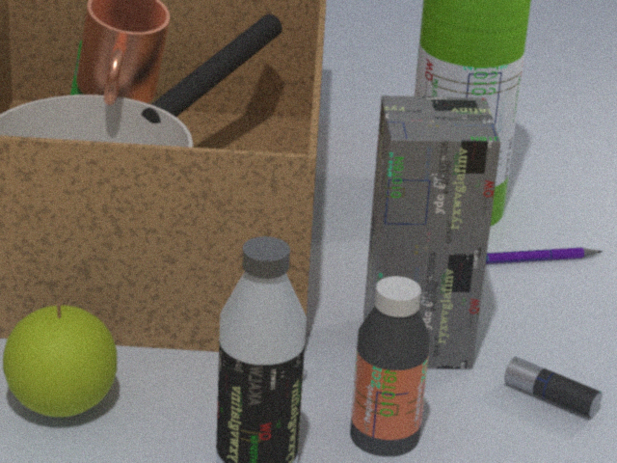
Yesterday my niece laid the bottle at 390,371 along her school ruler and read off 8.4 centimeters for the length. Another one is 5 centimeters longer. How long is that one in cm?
13.4 centimeters
